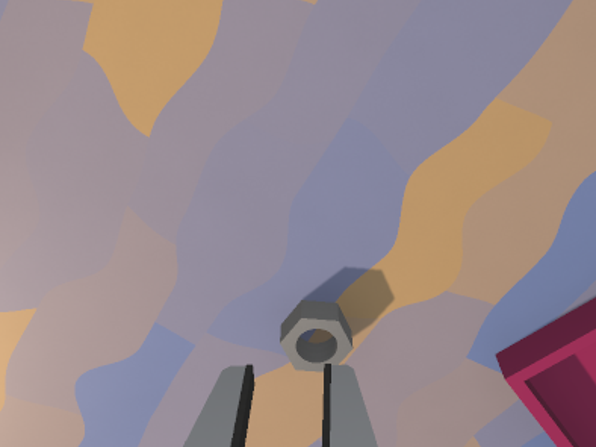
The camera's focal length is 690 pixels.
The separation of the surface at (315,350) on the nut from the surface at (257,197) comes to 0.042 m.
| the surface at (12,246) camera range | 0.162 m |
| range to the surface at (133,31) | 0.141 m |
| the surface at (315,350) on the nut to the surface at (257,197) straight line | 0.042 m |
